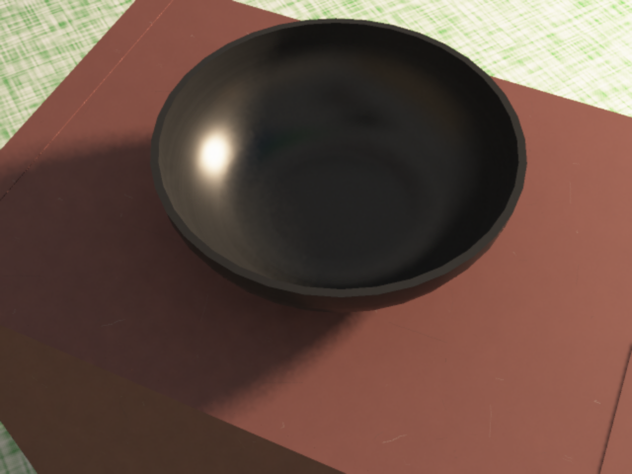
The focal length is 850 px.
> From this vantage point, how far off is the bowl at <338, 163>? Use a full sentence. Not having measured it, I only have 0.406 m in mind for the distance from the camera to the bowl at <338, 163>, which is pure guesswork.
The bowl at <338, 163> sits 0.359 m from the camera.
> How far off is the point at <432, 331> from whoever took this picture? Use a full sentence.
Relative to the camera, the point at <432, 331> sits at a depth of 0.315 m.
